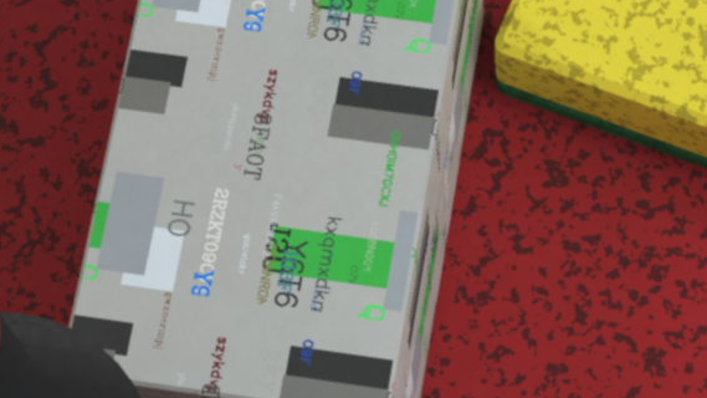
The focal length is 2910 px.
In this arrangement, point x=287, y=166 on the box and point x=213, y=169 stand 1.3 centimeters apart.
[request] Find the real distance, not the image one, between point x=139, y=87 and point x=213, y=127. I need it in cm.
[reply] 1.5 centimeters
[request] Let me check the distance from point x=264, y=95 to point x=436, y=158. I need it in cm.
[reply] 3.3 centimeters
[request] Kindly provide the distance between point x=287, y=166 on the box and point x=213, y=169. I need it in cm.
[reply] 1.3 centimeters
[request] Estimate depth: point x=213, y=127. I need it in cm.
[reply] 50.8 centimeters
